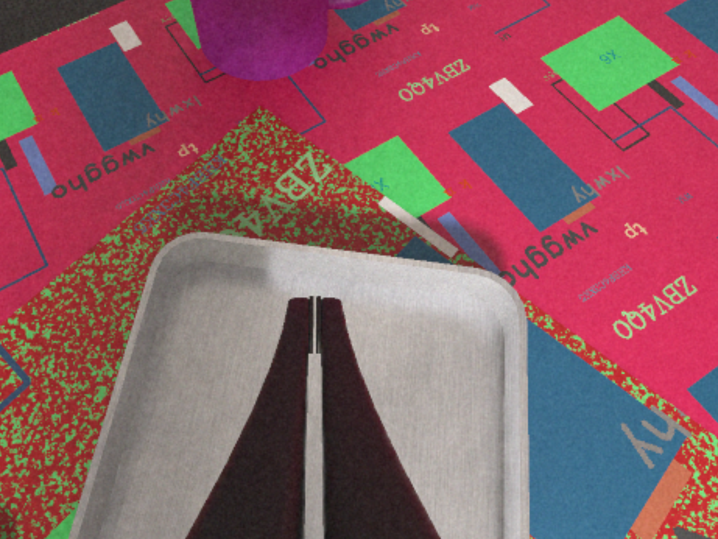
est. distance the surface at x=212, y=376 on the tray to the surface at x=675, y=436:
200 mm
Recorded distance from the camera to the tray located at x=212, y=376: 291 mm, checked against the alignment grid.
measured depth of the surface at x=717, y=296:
326 mm
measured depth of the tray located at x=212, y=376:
291 mm
